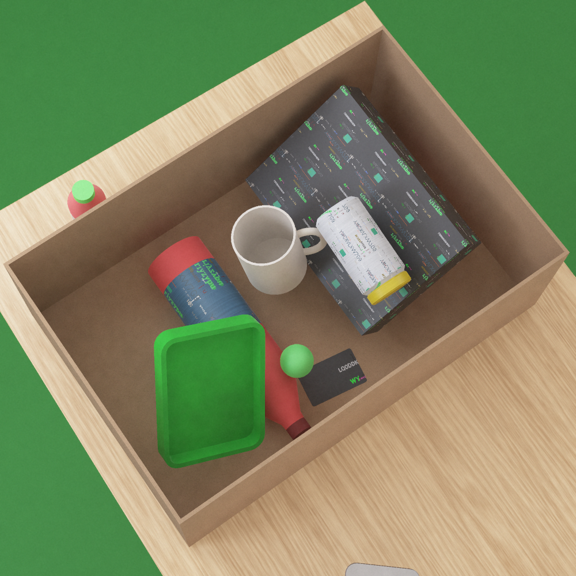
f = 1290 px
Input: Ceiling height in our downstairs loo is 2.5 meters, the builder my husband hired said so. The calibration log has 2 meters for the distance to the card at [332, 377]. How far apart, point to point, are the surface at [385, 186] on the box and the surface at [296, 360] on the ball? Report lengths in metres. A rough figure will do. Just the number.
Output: 0.3
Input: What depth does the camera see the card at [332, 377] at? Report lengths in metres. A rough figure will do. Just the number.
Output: 2
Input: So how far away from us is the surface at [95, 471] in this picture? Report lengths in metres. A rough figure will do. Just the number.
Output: 3
